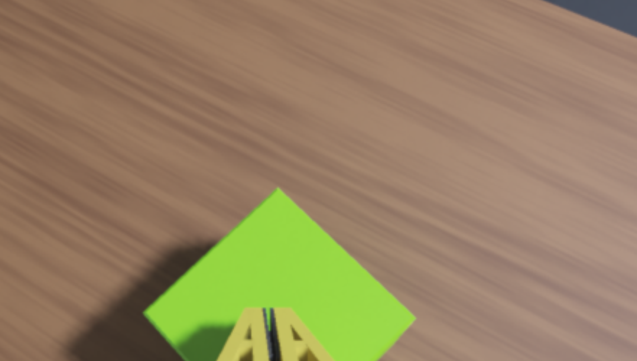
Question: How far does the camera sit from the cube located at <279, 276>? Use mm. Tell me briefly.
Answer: Maybe 182 millimetres.

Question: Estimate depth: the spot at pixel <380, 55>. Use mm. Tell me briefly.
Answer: Depth: 263 millimetres.

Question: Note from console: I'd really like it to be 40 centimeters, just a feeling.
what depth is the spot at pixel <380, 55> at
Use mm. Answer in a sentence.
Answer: I'd say 263 millimetres.

